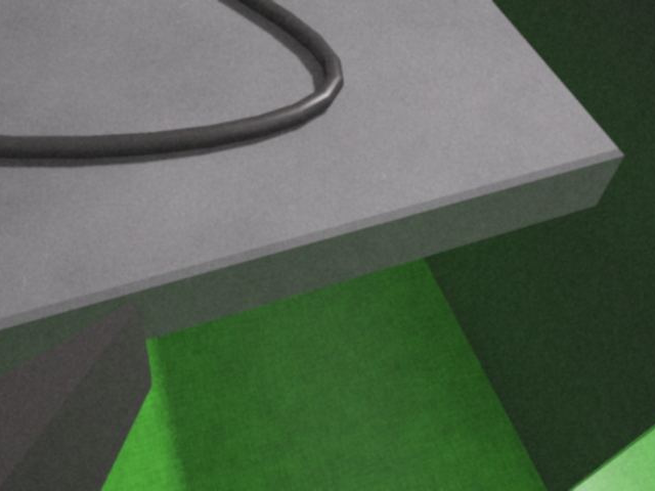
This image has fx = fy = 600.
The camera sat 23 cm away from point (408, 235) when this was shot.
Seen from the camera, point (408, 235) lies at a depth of 23 cm.
